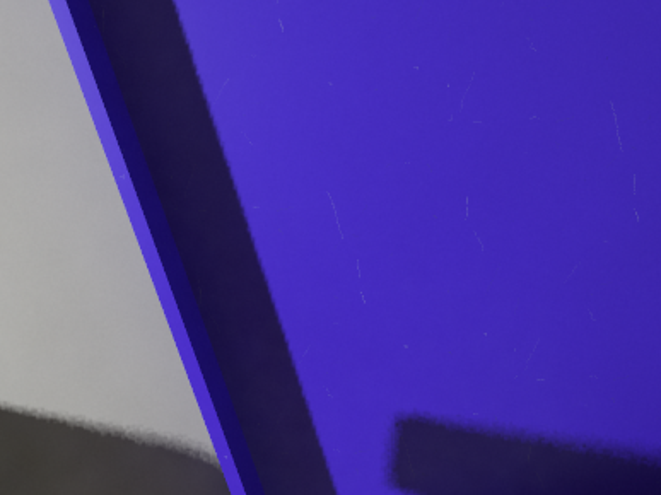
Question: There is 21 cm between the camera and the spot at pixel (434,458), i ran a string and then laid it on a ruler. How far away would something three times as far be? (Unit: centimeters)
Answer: 63 cm

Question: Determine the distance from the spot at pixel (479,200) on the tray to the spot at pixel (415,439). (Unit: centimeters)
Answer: 6 cm

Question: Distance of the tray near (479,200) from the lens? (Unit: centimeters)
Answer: 19.6 cm

